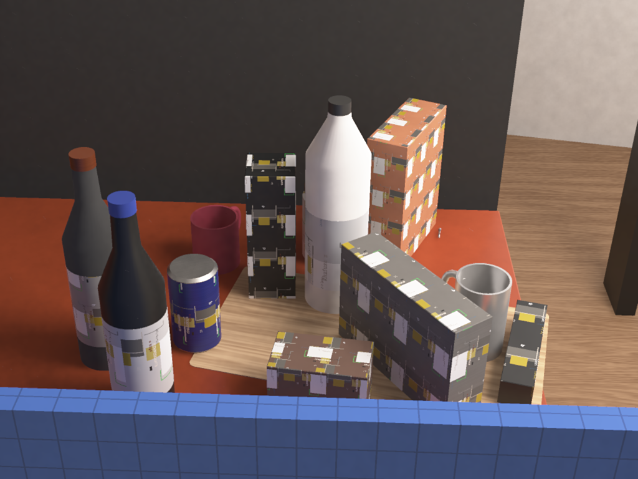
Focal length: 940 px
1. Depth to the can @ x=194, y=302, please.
The depth is 48 inches.
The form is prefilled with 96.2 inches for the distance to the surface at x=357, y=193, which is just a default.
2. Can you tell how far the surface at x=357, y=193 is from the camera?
Its depth is about 49.2 inches.
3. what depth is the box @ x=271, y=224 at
It's roughly 51.5 inches from the lens.
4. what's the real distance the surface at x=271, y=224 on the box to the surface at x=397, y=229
Looks like 8 inches.
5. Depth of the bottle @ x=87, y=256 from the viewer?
44.9 inches or so.
